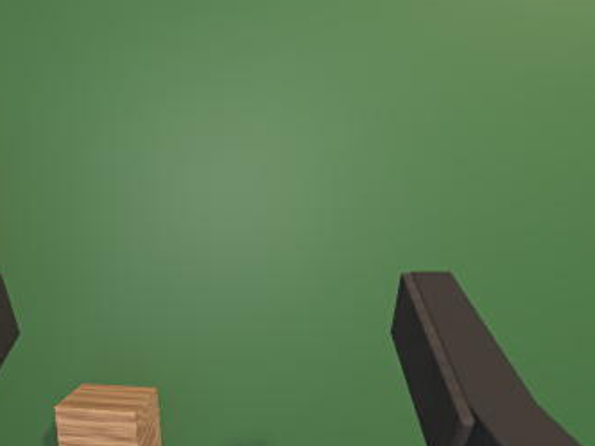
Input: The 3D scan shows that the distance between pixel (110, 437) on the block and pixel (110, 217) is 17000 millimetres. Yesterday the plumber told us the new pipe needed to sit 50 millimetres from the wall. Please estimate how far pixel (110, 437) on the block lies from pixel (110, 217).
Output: It looks closer to 68 millimetres, so I'd double-check that 17000 millimetres.
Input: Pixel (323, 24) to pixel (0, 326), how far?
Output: 110 millimetres
